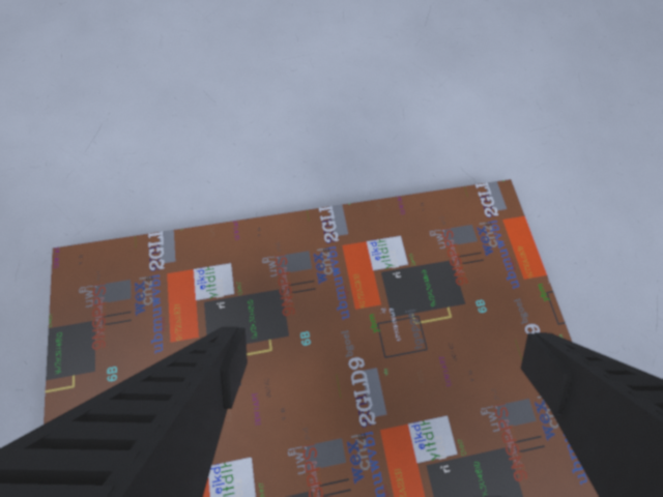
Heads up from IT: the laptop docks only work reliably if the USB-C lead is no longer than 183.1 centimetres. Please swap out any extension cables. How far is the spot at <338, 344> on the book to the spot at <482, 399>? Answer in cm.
6.4 centimetres
